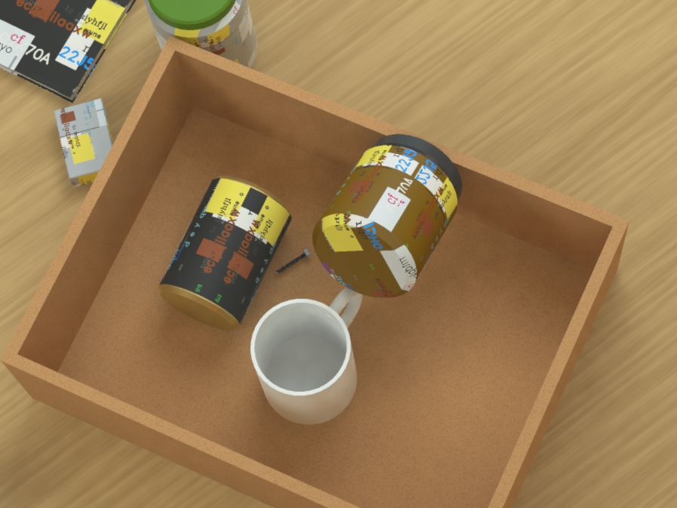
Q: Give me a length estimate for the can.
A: approx. 0.4 ft
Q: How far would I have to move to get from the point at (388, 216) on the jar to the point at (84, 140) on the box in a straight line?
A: approx. 1.1 ft
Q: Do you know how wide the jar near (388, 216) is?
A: approx. 0.3 ft
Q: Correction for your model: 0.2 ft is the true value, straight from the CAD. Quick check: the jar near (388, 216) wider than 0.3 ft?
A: no
